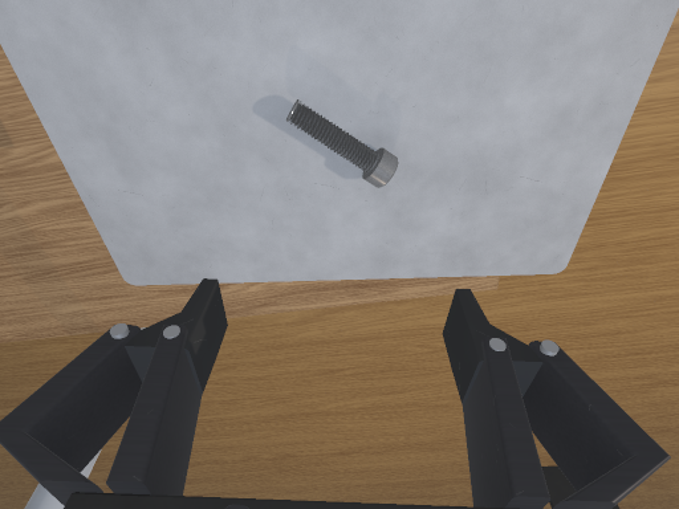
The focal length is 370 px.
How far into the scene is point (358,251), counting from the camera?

~39.6 cm

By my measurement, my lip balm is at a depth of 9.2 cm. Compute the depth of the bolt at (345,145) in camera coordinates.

~30.1 cm

